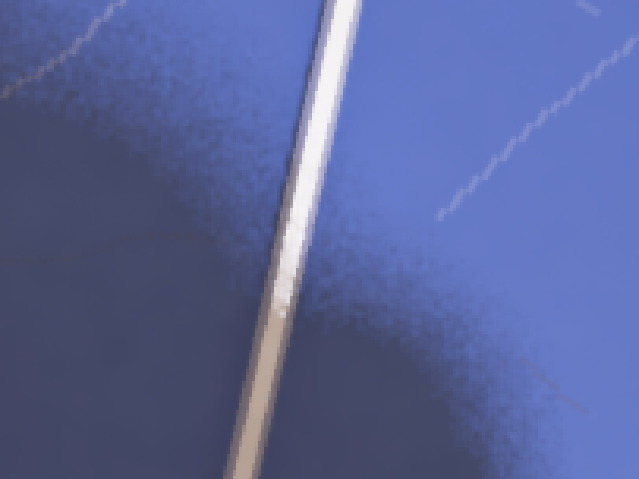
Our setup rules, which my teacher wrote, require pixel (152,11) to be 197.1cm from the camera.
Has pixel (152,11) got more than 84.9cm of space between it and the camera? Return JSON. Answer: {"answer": false}
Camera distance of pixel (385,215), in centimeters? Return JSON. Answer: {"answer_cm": 14.7}
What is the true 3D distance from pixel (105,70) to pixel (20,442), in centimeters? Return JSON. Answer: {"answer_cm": 4.4}
